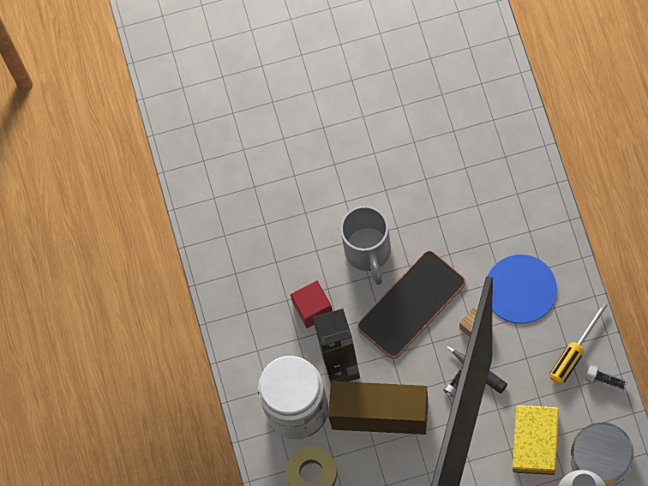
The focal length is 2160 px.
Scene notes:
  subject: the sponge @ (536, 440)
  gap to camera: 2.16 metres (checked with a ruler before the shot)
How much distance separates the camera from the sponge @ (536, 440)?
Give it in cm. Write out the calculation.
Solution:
Distance = 216.0 cm, as given
There's nothing to calculate: the depth is 216.0 cm.
